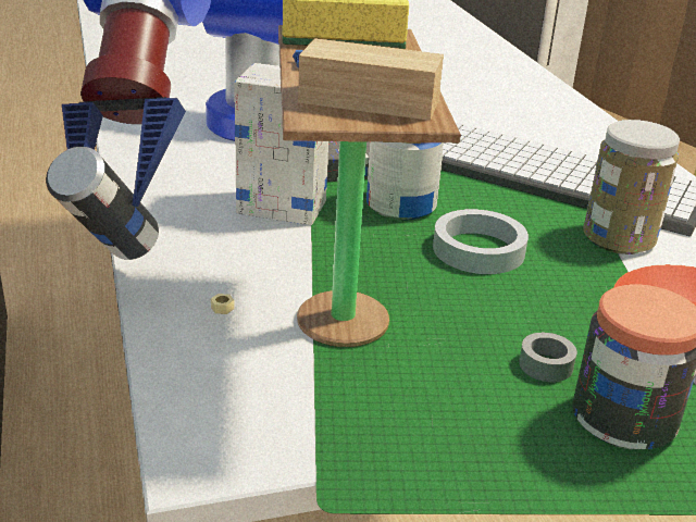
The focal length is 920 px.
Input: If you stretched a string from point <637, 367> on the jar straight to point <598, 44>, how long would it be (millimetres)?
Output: 3226 millimeters
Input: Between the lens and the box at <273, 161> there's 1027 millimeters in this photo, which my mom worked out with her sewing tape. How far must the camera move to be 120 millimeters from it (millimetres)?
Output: 907 millimeters
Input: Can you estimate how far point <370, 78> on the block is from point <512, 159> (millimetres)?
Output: 571 millimeters
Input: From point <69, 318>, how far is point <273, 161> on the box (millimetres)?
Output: 1502 millimeters
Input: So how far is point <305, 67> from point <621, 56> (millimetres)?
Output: 3342 millimeters
